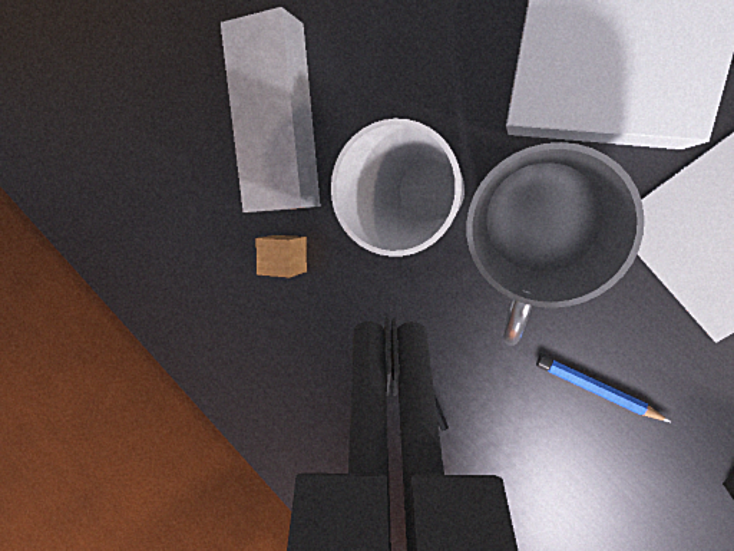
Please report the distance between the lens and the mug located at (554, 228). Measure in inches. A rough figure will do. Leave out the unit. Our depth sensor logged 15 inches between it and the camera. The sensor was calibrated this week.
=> 15
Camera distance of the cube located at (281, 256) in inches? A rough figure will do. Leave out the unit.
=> 17
